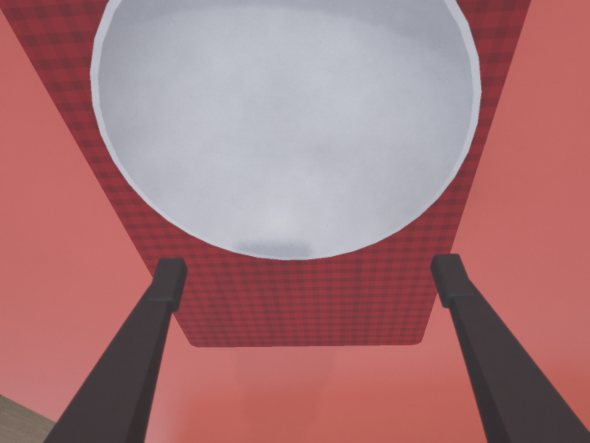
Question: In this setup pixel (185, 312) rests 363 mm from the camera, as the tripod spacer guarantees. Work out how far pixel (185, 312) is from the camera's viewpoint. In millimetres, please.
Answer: 363 mm.

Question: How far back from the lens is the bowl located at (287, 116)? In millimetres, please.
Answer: 209 mm.

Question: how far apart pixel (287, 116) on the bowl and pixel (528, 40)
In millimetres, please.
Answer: 123 mm.

